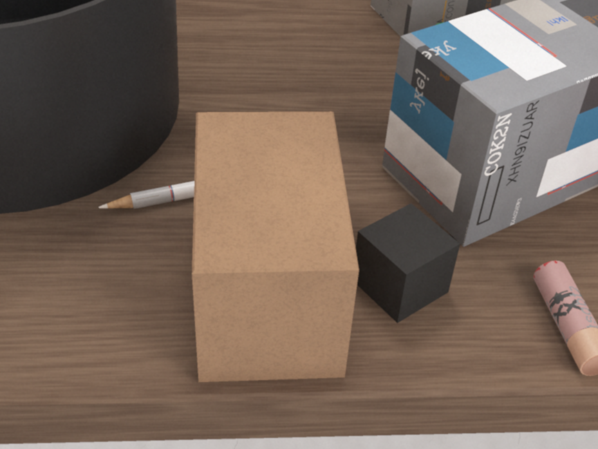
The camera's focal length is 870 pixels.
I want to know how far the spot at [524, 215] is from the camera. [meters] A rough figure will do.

Close to 0.4 m.

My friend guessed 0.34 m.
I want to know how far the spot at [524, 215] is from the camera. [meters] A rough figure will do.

Roughly 0.4 m.

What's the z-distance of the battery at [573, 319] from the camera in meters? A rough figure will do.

The battery at [573, 319] sits about 0.35 m away.

